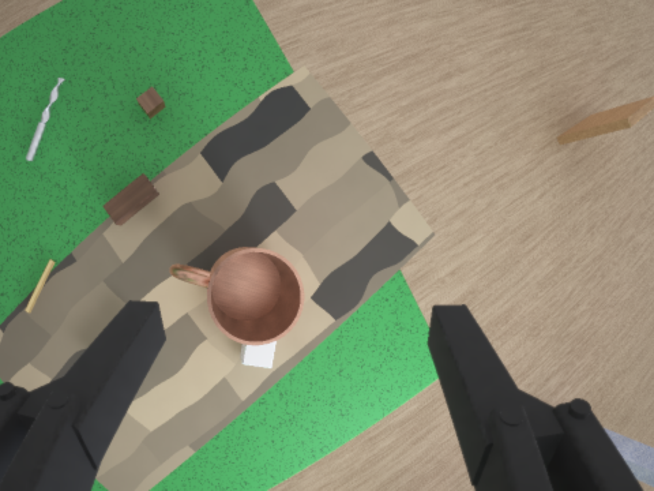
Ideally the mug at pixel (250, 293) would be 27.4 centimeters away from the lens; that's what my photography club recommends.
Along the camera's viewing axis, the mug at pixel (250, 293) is 42.6 centimeters out.
